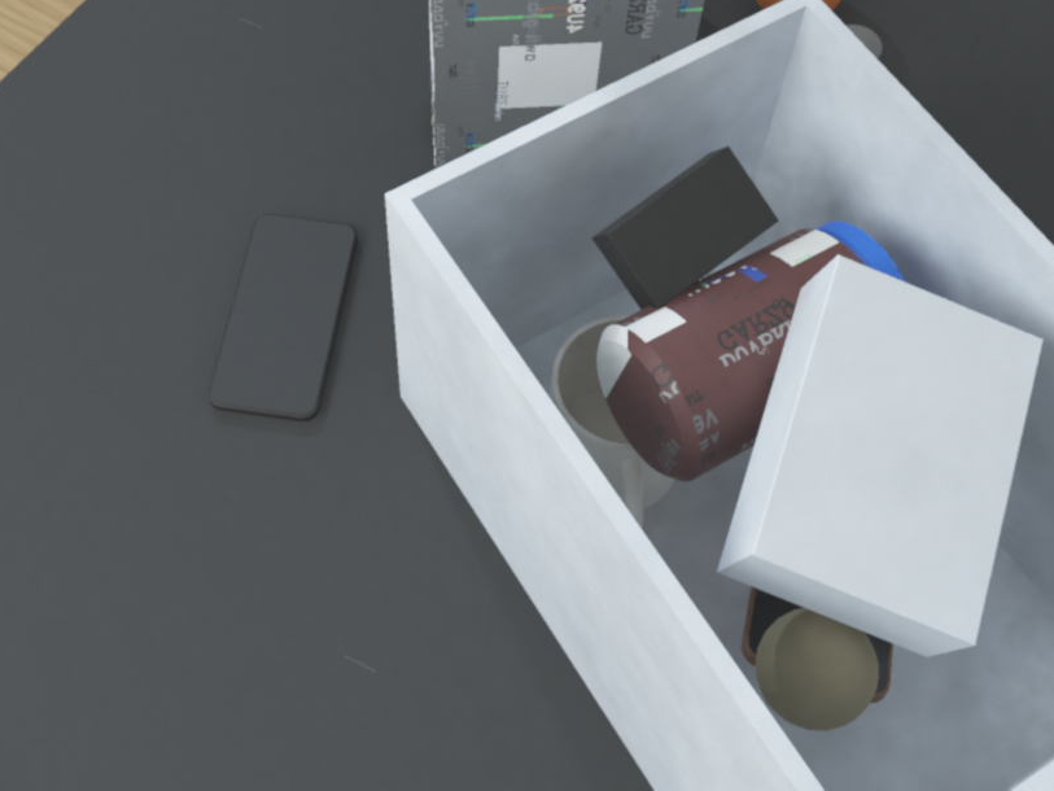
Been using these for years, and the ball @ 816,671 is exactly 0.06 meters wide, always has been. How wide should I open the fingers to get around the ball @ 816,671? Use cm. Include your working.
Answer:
Actual size = 6.0 cm (given)
No estimate is needed, so the answer is 6.0 cm.
